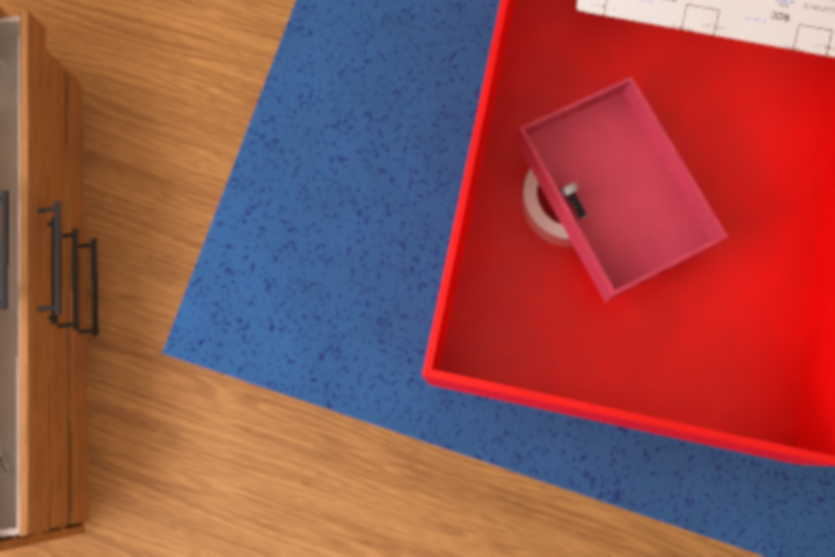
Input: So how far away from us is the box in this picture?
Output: 1.119 metres
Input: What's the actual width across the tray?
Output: 0.155 metres
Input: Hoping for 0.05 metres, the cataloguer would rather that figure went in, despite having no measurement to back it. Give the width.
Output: 0.155 metres
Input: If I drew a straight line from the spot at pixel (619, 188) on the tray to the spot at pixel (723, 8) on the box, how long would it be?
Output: 0.231 metres
